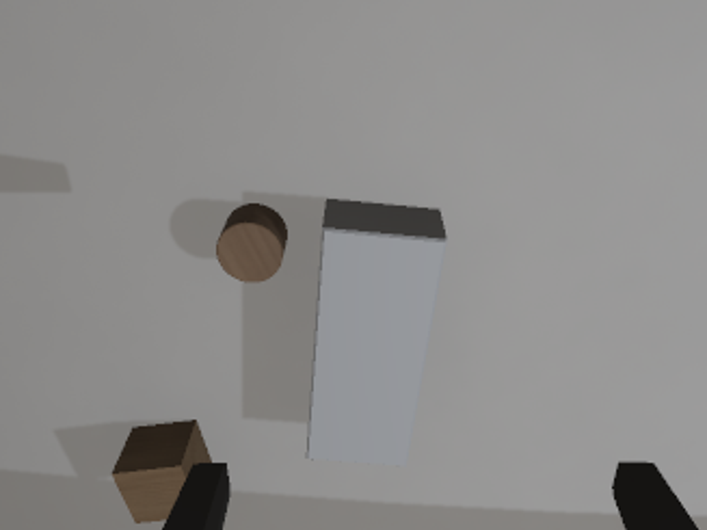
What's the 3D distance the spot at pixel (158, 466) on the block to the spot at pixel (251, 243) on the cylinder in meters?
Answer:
About 0.123 meters apart.
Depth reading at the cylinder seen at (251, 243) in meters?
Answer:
I'd say 0.274 meters.
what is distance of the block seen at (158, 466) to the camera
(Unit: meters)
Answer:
About 0.314 meters.
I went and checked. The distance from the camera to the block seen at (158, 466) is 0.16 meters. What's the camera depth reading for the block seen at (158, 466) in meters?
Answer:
It's 0.16 meters.
